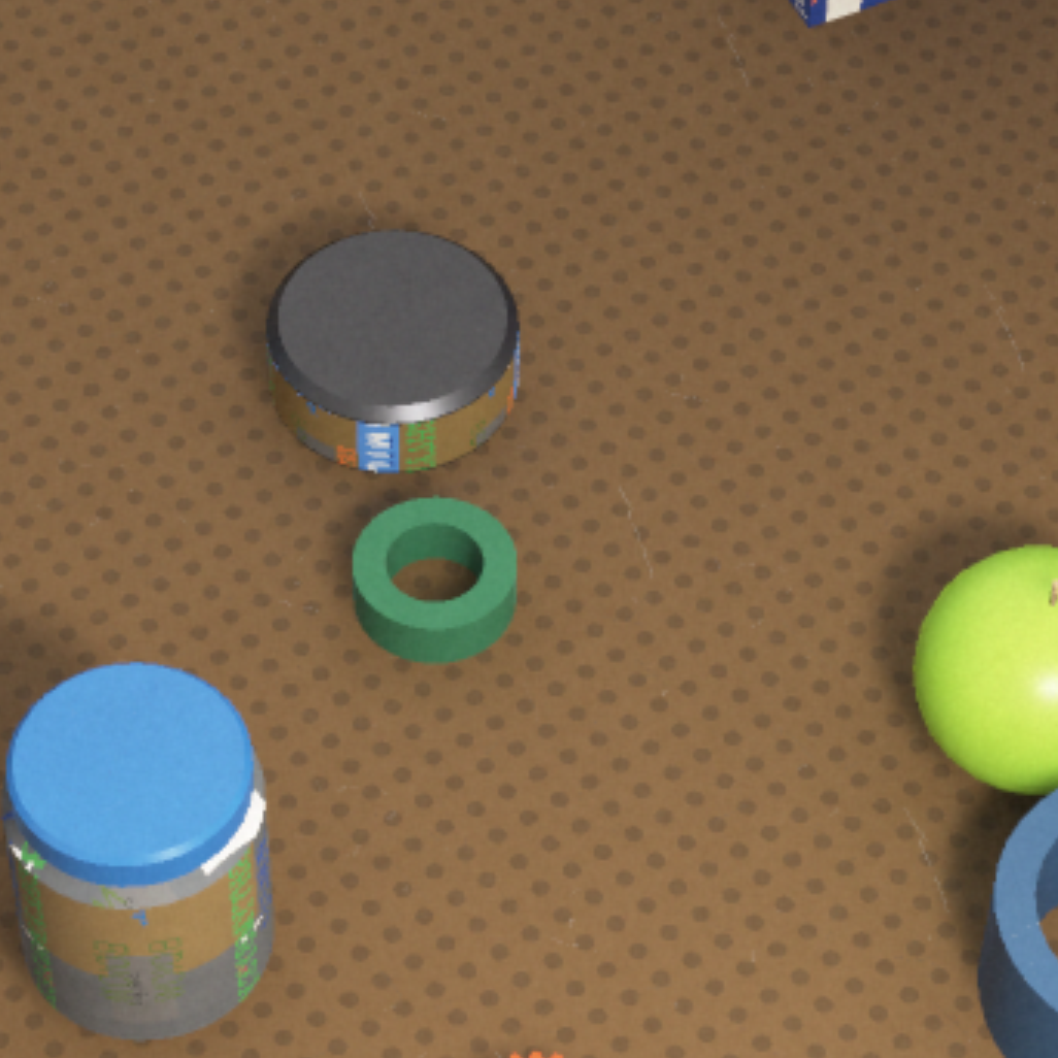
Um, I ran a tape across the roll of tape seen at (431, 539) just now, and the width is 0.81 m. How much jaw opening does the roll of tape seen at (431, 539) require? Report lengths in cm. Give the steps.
0.81 m can't be right, so I'll go by the picture.
Distance from the camera ≈ 132.3 cm
Edges: (354, 581), (515, 581)
Span in the image = 515 - 354 = 161 px
Focal length ≈ 4080 px
Real span = distance from the camera · span in the image / focal length = 132.3 · 161 / 4080 = 5.2 cm
